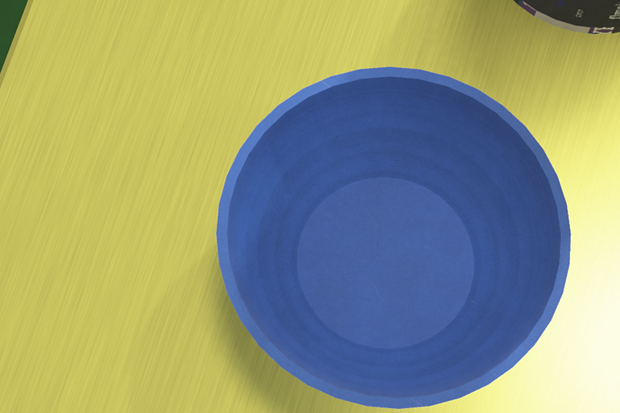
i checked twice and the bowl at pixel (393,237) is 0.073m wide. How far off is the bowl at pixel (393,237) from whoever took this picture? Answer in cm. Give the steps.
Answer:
Physical size ≈ 7.3 cm, as given
Edge pixels: (269, 113), (518, 361)
Size in pixels = sqrt((518 - 269)^2 + (361 - 113)^2) = 351 px
Focal length ≈ 2470 px
Distance = focal length * physical size / size in pixels = 2470 * 7.3 / 351 = 51.4 cm
